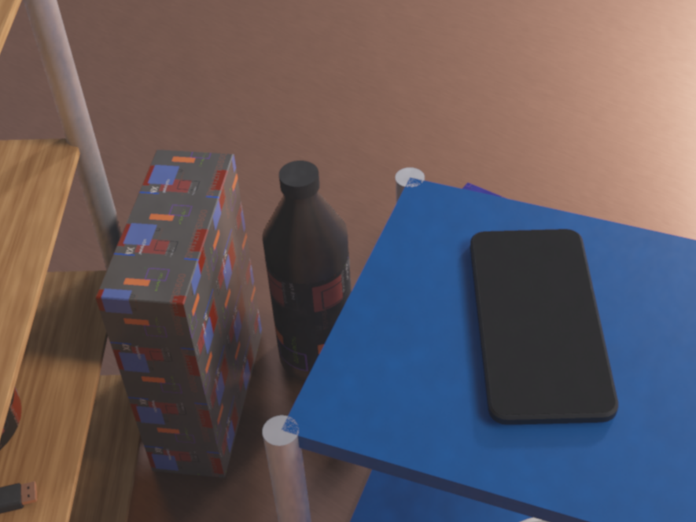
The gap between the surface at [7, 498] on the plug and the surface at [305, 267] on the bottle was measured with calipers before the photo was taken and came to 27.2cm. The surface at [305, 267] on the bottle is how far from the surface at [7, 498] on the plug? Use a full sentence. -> As the crow flies, the surface at [7, 498] on the plug to the surface at [305, 267] on the bottle is 27.2cm.
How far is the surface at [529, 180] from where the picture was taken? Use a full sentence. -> The camera is separated from the surface at [529, 180] by 107.2cm.
